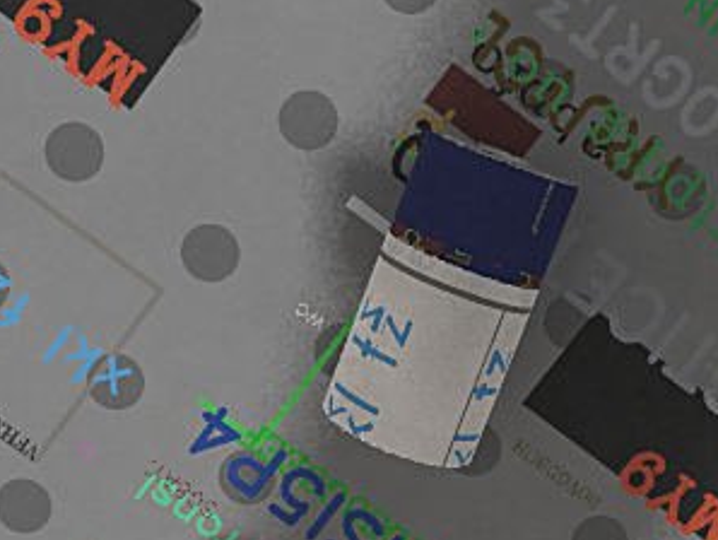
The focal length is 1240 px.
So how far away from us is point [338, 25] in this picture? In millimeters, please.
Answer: about 265 millimetres
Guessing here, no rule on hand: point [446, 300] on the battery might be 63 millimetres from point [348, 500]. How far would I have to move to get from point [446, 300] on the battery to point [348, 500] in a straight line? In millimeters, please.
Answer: about 65 millimetres
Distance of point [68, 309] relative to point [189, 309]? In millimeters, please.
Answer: about 26 millimetres
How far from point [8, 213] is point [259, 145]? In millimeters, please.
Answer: about 57 millimetres
